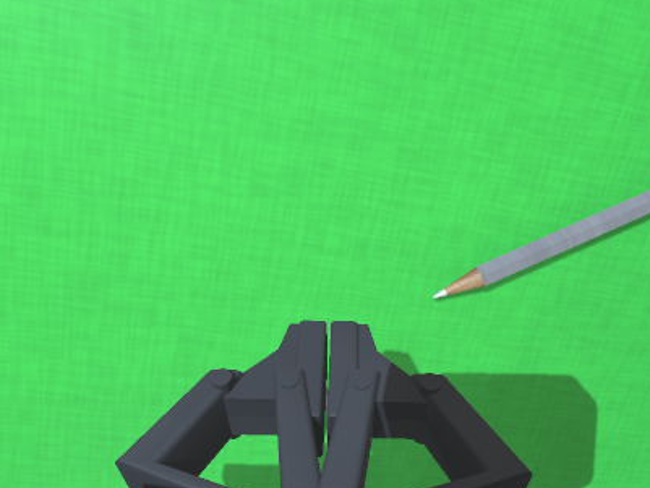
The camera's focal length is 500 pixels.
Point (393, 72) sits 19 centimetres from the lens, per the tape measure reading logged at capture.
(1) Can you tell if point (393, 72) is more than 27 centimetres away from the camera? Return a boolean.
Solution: false
